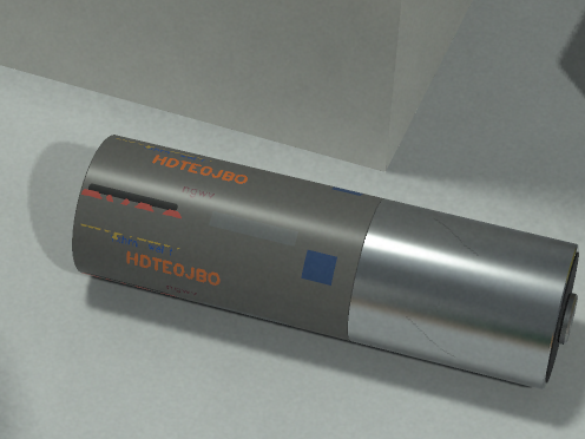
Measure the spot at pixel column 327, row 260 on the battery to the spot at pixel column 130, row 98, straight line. 2.5 inches or so.
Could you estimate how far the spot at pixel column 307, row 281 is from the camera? It's 10.8 inches away.
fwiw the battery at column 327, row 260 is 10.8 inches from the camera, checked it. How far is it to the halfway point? That would be 5.4 inches.
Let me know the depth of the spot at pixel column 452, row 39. It's 13.3 inches away.
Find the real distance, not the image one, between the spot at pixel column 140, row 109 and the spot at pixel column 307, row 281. Straight line: 2.4 inches.
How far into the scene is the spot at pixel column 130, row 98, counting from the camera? That's 12.8 inches.
